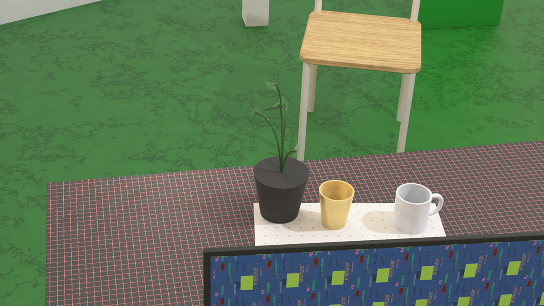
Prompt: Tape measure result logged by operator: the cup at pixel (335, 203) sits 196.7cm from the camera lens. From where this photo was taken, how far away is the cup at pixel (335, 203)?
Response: 196.7cm

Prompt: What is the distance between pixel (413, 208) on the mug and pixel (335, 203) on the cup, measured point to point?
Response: 18.1cm

